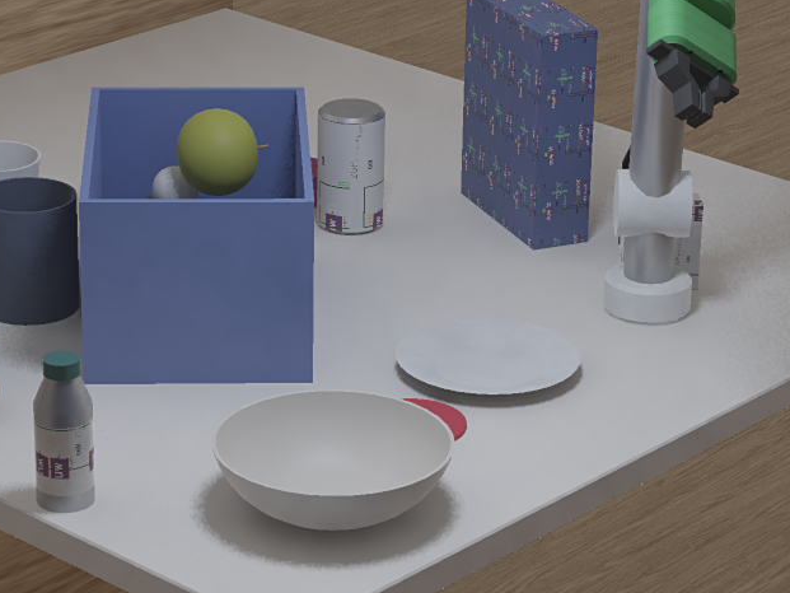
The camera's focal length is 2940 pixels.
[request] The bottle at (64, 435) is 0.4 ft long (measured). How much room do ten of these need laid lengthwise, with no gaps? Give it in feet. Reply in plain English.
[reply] Going by the figure you gave, it's 4 ft.
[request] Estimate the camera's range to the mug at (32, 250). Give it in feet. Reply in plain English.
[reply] The camera is separated from the mug at (32, 250) by 8.1 ft.
